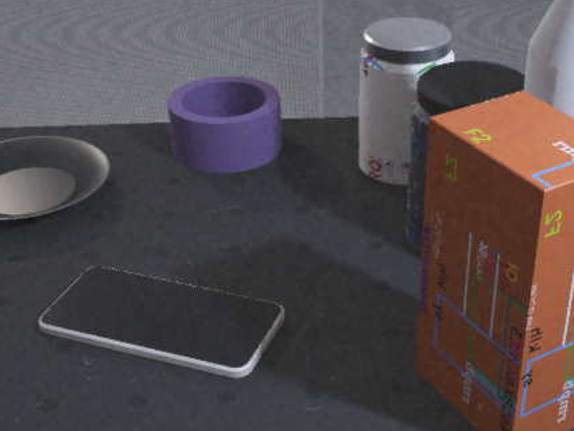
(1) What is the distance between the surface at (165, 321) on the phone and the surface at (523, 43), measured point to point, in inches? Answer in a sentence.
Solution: I get 102.7 in.
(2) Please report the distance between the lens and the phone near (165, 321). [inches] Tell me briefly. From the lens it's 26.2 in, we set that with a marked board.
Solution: 26.2 in, as you mentioned.
